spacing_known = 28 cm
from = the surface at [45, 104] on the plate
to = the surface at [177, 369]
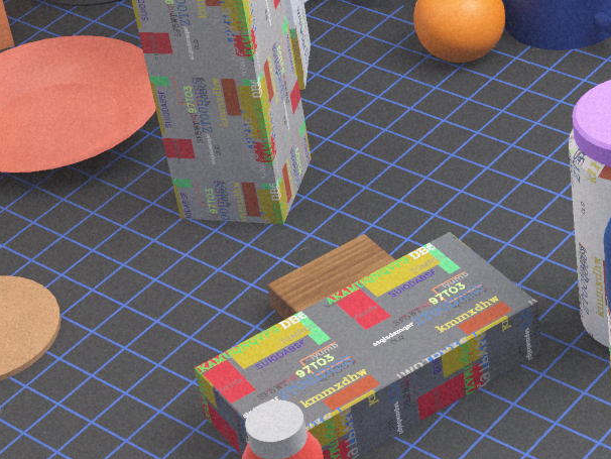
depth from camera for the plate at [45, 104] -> about 126 cm
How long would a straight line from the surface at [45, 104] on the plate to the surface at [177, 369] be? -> 28 cm
